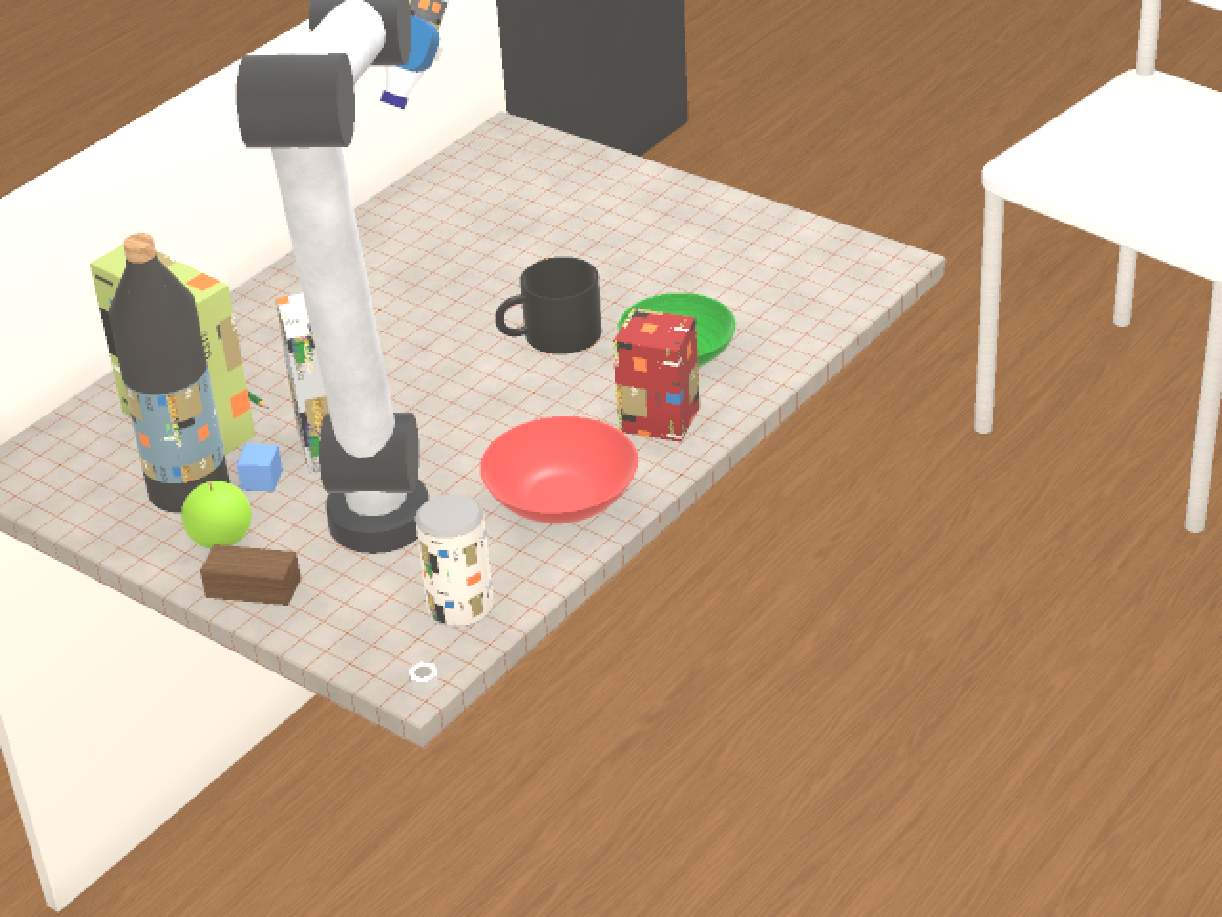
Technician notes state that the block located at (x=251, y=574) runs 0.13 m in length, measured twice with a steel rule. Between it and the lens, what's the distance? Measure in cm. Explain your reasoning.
Actual span ~ 13.0 cm, as given
Endpoints: (201, 570), (298, 579)
Span in pixels = sqrt((298 - 201)**2 + (579 - 570)**2) = 97 px
Focal length ~ 2350 px
Depth = focal length * actual span / span in pixels = 2350 * 13.0 / 97 = 314.9 cm
